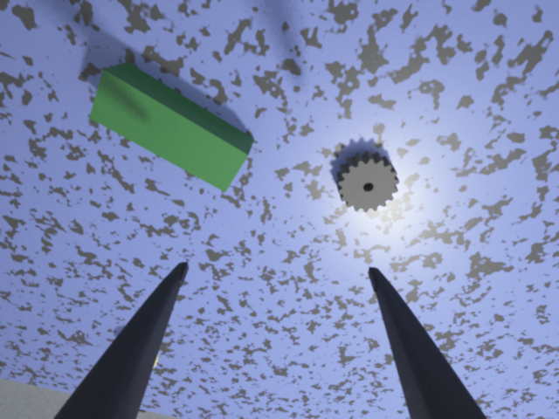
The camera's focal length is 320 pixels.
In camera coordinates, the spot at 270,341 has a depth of 389 mm.
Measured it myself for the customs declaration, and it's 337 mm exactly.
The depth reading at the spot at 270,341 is 337 mm.
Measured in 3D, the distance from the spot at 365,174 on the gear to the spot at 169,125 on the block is 126 mm.
